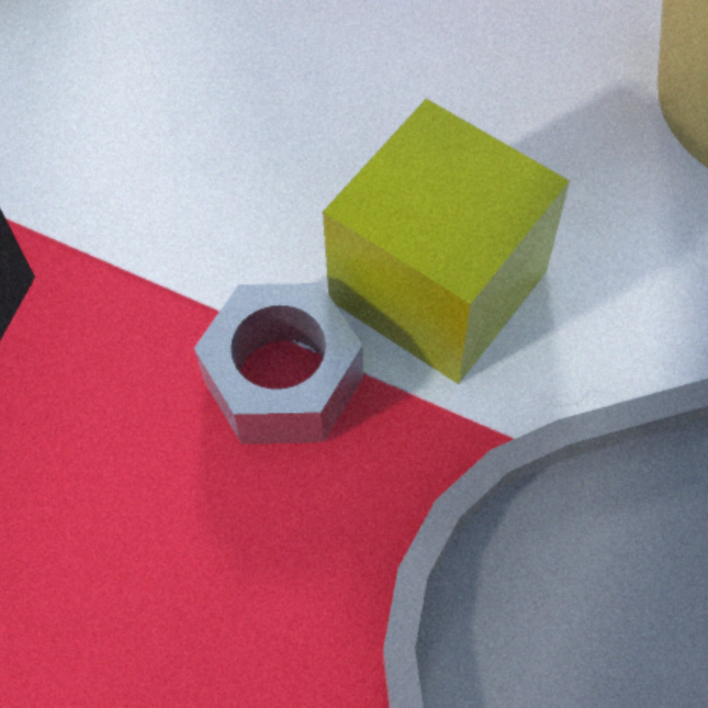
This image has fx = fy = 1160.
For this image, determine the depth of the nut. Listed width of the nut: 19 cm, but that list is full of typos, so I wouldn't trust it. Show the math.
Real size: about 3.5 cm
Opposite edges: (200, 365), (362, 361)
Size in the image = sqrt((362 - 200)^2 + (365 - 361)^2) = 162 px
Distance from the camera = focal length * real size / size in the image = 1160 * 3.5 / 162 = 25.1 cm
